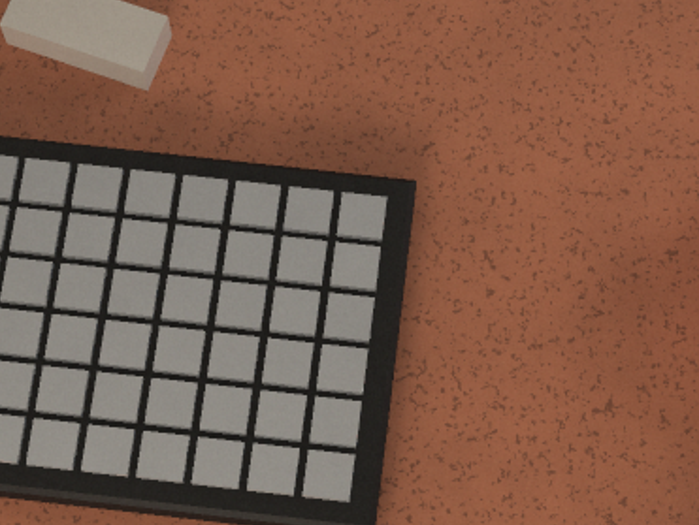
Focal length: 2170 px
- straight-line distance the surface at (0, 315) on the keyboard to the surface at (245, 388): 9 centimetres
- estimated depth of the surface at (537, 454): 76 centimetres
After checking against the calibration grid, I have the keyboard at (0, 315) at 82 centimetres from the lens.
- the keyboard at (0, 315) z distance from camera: 82 centimetres
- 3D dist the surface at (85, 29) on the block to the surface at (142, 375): 14 centimetres
